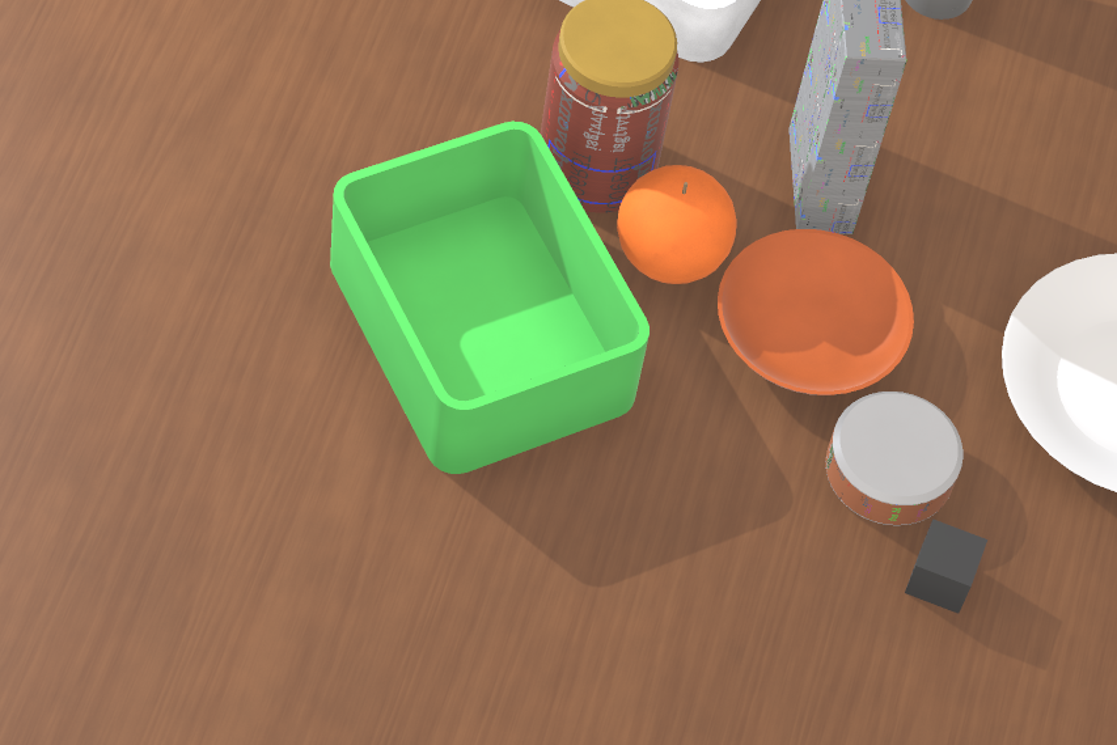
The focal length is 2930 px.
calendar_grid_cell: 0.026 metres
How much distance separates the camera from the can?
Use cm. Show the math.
True size ~ 8.3 cm
Edge pixels: (833, 433), (953, 483)
Size in pixels = sqrt((953 - 833)**2 + (483 - 433)**2) = 130 px
Depth = focal length * true size / size in pixels = 2930 * 8.3 / 130 = 187.1 cm
